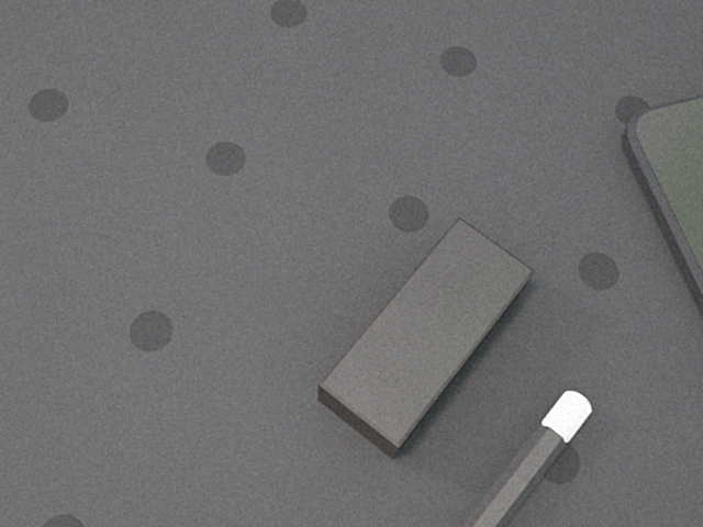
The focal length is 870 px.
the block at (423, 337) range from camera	21.3 cm
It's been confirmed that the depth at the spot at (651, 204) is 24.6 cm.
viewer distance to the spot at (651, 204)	24.6 cm
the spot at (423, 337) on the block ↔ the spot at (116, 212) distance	9.3 cm
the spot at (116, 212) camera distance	24.1 cm
